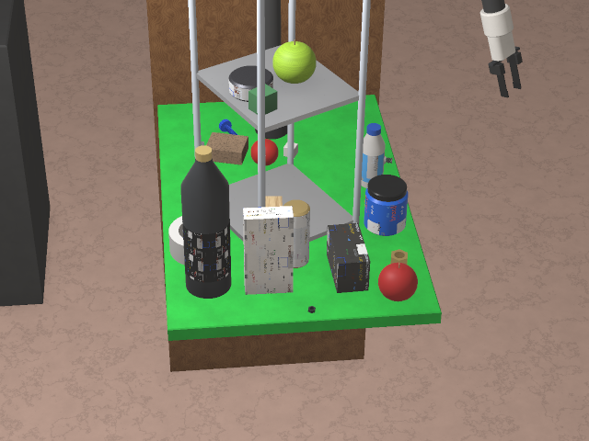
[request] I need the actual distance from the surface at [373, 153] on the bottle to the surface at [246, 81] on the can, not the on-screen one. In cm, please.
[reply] 39
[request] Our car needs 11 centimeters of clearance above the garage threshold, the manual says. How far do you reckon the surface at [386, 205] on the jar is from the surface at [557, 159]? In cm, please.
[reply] 196
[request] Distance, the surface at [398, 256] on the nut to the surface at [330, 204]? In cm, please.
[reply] 21
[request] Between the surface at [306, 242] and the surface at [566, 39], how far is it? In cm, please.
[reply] 287
